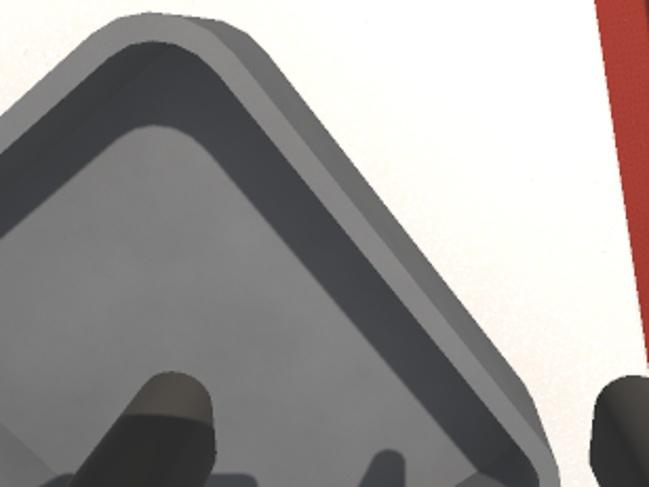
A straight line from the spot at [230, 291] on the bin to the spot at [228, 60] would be 0.102 metres long.
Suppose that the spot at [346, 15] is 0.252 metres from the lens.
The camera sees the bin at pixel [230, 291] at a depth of 0.28 metres.
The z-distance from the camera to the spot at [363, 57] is 0.255 metres.
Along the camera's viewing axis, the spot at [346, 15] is 0.252 metres out.
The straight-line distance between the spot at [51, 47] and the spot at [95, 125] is 0.029 metres.
